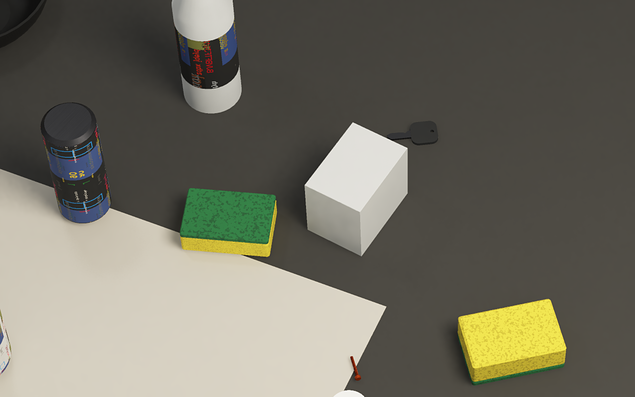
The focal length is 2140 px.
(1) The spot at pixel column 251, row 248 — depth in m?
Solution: 2.08 m
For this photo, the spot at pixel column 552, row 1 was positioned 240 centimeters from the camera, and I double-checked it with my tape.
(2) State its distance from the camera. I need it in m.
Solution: 2.4 m
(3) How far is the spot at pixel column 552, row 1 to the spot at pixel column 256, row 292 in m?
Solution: 0.5 m
